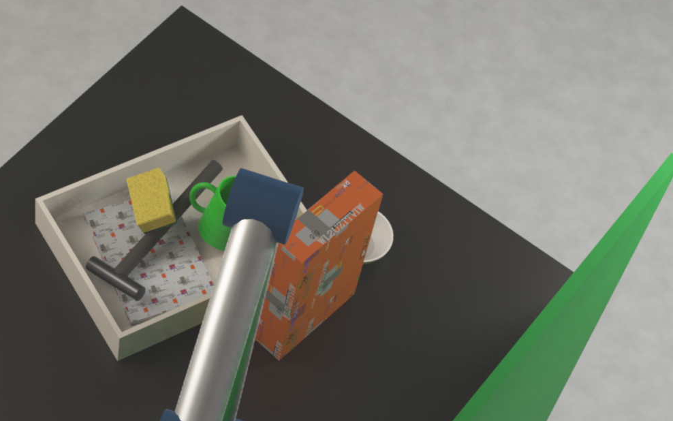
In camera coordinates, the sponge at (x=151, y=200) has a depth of 302 cm.
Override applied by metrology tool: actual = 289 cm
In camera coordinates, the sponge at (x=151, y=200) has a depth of 289 cm.
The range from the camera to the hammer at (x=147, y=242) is 290 cm.
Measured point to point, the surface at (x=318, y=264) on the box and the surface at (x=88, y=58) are 159 cm apart.
